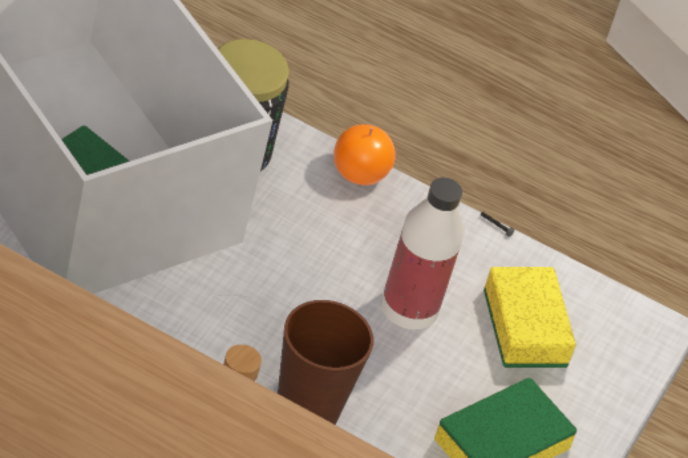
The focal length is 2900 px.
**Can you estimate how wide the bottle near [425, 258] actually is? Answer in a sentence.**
Edge to edge, the bottle near [425, 258] spans 0.05 meters.

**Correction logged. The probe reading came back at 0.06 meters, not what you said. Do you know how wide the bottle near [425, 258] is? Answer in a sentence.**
Edge to edge, the bottle near [425, 258] spans 0.06 meters.

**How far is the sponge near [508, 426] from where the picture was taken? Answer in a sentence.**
Along the camera's viewing axis, the sponge near [508, 426] is 2.89 meters out.

